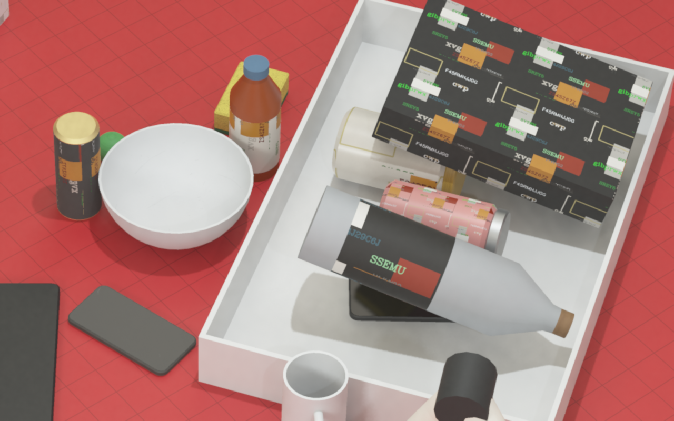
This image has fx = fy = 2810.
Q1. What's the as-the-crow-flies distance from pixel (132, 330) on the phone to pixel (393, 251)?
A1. about 0.32 m

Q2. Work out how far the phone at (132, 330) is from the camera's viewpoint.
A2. about 3.17 m

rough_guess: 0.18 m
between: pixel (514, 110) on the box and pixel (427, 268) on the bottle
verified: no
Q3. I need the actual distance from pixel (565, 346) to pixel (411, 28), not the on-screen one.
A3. about 0.51 m

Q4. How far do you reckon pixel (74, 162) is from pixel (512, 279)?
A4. about 0.53 m

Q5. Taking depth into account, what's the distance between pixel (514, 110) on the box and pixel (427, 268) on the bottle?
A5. about 0.27 m

